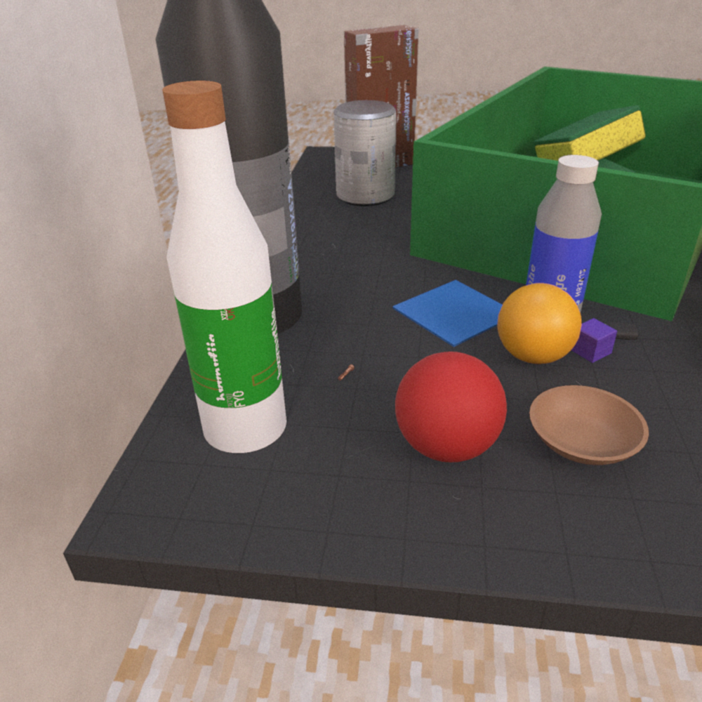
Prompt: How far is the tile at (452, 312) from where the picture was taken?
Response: 57.6 cm

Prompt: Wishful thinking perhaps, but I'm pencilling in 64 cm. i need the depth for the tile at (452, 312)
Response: 57.6 cm

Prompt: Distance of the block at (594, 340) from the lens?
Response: 50.2 cm

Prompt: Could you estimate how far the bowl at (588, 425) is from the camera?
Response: 44.7 cm

